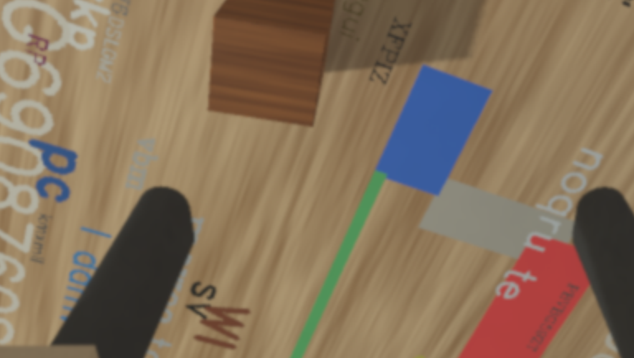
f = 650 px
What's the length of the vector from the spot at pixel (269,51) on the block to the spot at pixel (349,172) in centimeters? 9 centimetres
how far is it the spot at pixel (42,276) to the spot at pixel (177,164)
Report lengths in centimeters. 9.3 centimetres
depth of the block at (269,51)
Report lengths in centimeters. 20.6 centimetres
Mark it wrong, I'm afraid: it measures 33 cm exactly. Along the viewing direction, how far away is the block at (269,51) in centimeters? 33 centimetres
